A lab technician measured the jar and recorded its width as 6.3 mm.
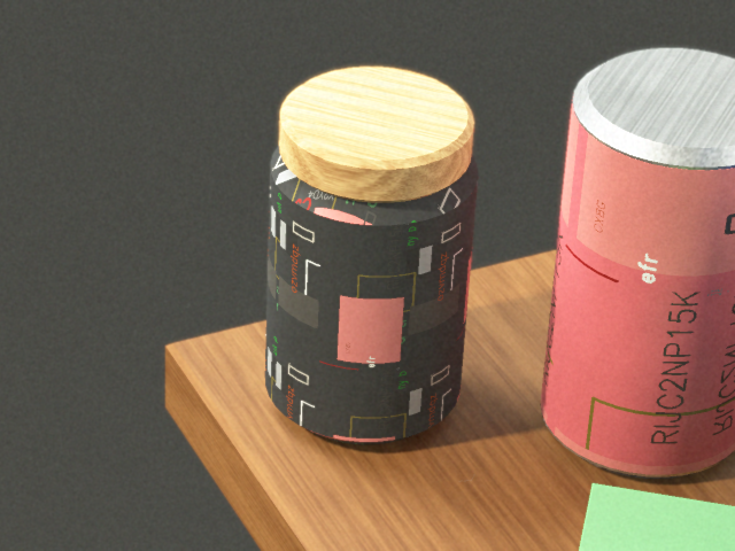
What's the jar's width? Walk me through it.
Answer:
6.3 mm can't be right, so I'll go by the picture.
Depth ~ 75.9 cm
Edges: (268, 252), (471, 258)
Span in pixels = sqrt((471 - 268)**2 + (258 - 252)**2) = 203 px
Focal length ~ 2460 px
Physical span = depth * span in pixels / focal length = 75.9 * 203 / 2460 = 6.3 cm
